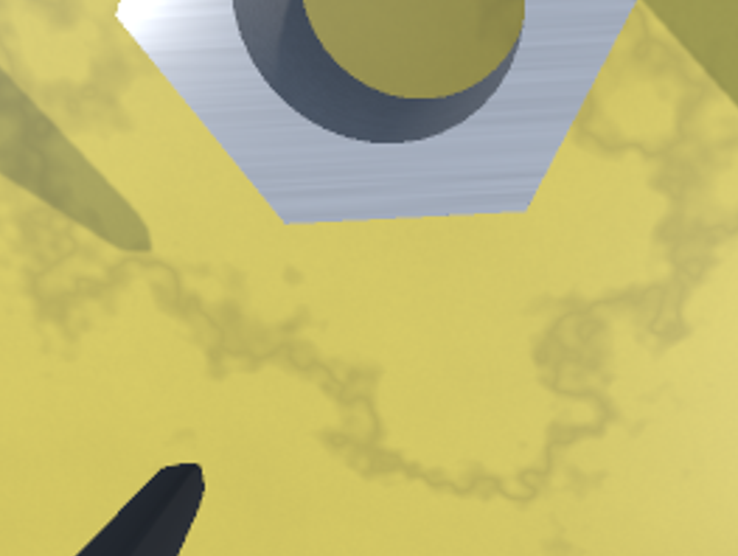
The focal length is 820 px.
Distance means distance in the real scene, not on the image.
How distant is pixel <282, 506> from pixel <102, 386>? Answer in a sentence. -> It comes to 2.8 centimeters.
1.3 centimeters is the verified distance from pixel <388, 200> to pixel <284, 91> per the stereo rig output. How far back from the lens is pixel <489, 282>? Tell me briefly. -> 9.7 centimeters.
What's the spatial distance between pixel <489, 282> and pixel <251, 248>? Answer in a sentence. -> I get 2.8 centimeters.
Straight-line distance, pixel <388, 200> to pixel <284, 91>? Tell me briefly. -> Straight line: 1.3 centimeters.
